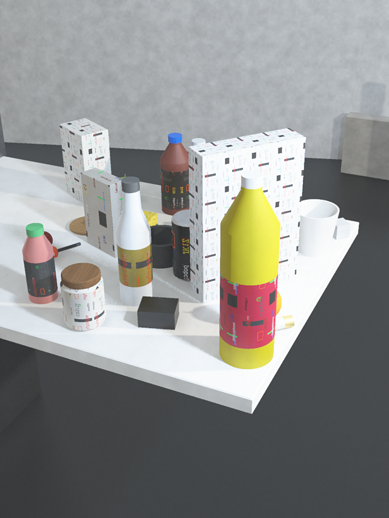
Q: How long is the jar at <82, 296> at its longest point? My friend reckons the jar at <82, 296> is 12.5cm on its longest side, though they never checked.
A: 11.3cm
